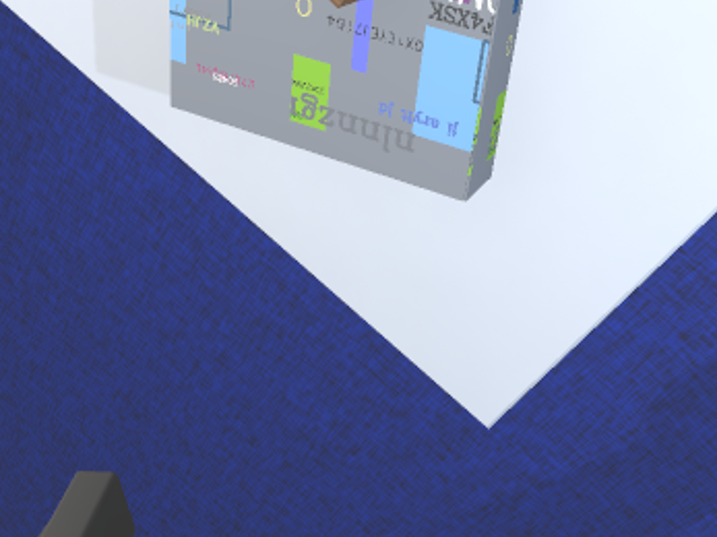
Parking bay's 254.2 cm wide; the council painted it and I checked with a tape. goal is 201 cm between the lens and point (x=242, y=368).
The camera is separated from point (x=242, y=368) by 165.8 cm.
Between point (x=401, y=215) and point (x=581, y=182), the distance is 9.9 cm.
